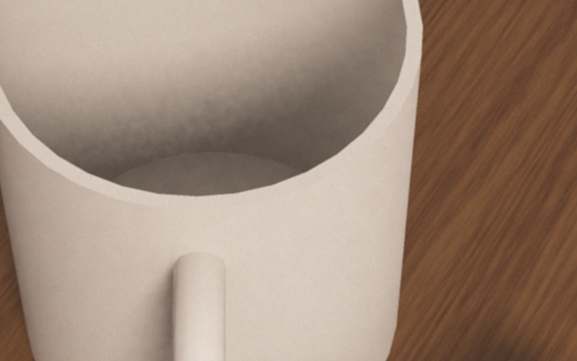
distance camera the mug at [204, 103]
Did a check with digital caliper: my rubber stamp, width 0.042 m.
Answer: 0.491 m
